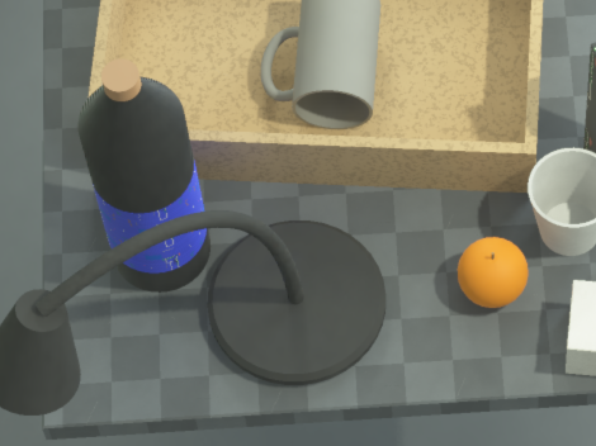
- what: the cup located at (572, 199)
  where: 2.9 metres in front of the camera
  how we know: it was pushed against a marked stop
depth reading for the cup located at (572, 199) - 2.9 metres
